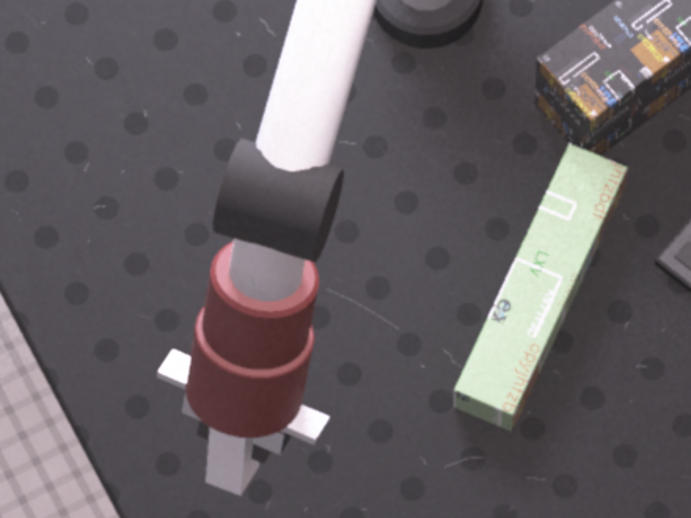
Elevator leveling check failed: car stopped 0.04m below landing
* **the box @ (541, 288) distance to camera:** 3.9m.
